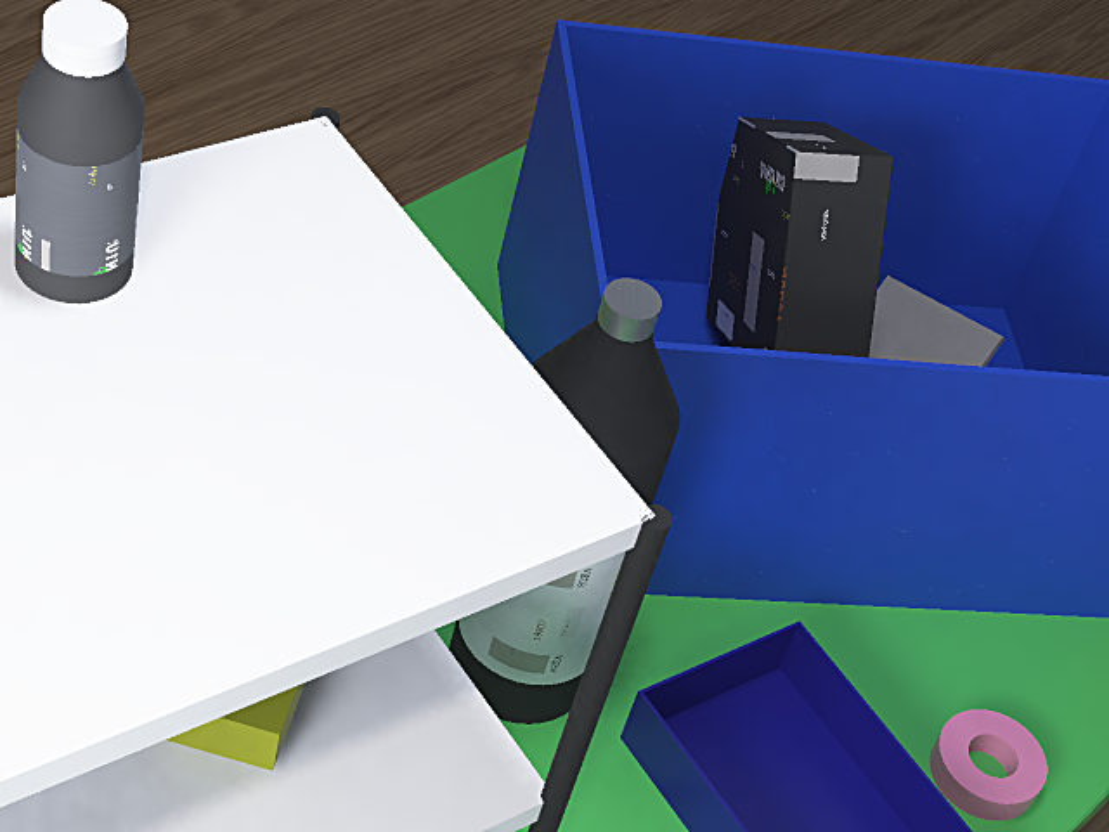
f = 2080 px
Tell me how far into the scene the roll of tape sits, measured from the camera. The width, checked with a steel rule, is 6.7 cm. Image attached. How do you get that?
Real span ≈ 6.7 cm (from the question)
Edge pixels: (939, 733), (1035, 796)
Span in the image = √((1035 - 939)² + (796 - 733)²) = 115 px
Depth = focal length × real span / span in the image = 2080 × 6.7 / 115 = 121.2 cm
